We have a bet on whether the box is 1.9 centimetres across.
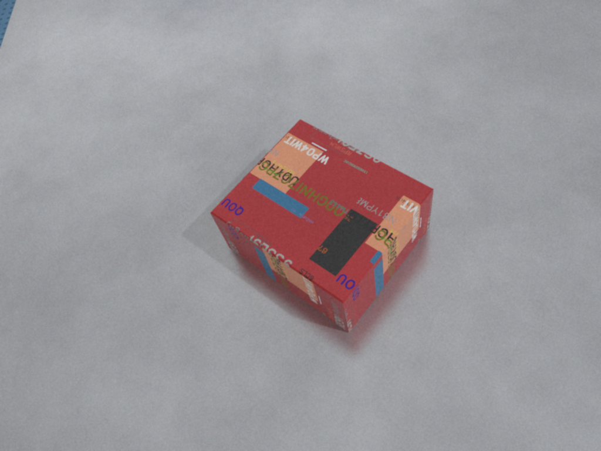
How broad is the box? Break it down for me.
Distance from the camera ≈ 26.7 cm
Edges: (256, 165), (399, 266)
Span in pixels = √((399 − 256)² + (266 − 165)²) = 175 px
Focal length ≈ 540 px
True span = distance from the camera × span in pixels / focal length = 26.7 × 175 / 540 = 8.7 cm
